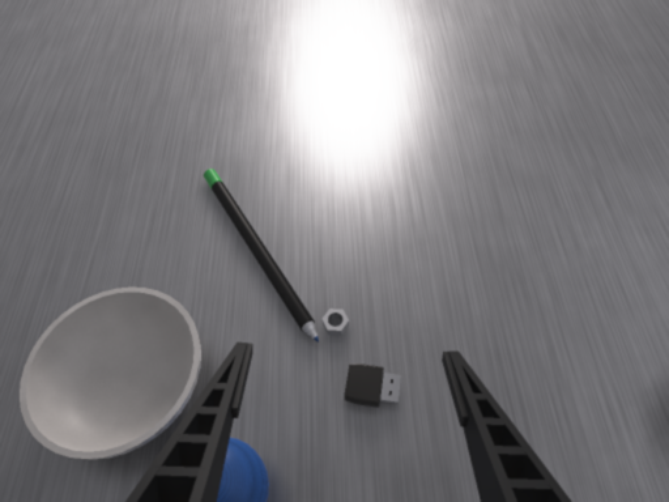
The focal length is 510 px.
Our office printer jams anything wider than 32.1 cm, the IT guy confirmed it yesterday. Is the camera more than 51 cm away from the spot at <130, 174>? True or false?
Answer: False.
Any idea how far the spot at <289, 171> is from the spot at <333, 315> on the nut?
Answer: 11.6 cm.
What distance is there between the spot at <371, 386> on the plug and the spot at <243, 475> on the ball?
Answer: 7.7 cm.
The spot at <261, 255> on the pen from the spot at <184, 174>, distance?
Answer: 9.7 cm.
